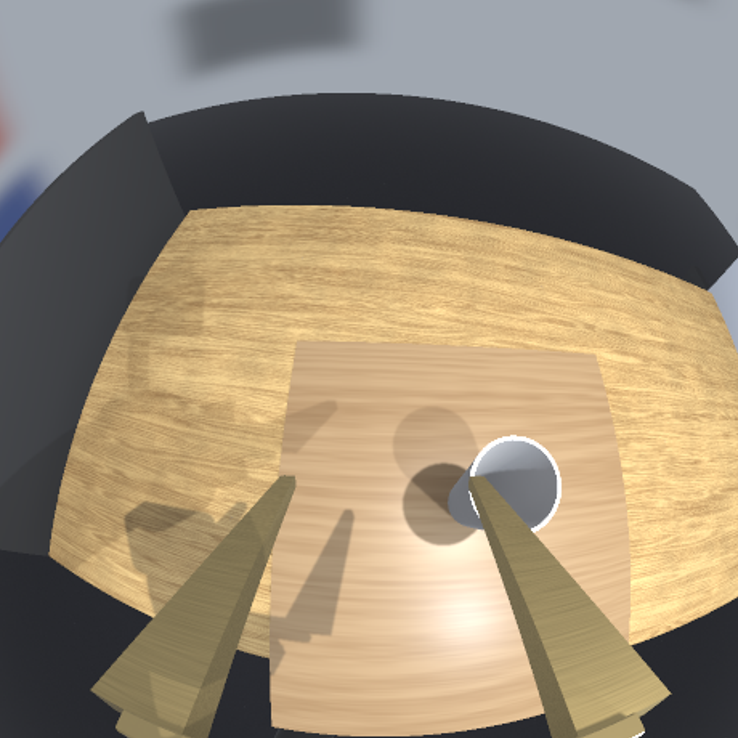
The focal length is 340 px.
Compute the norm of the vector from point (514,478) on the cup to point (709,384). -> approx. 0.453m
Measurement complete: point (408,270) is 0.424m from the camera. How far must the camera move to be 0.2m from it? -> 0.224m
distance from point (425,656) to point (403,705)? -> approx. 0.057m
